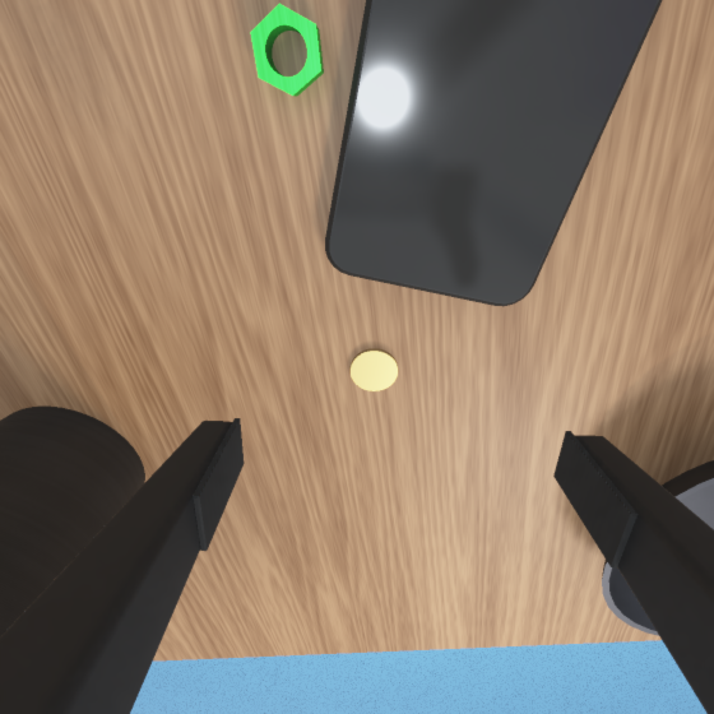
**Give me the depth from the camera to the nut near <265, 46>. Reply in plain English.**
The camera sees the nut near <265, 46> at a depth of 10.3cm.

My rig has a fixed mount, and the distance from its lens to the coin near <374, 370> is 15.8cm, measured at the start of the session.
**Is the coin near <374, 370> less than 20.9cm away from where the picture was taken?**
yep

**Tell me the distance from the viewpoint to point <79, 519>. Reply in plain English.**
Point <79, 519> has a depth from the camera of 14.3cm.

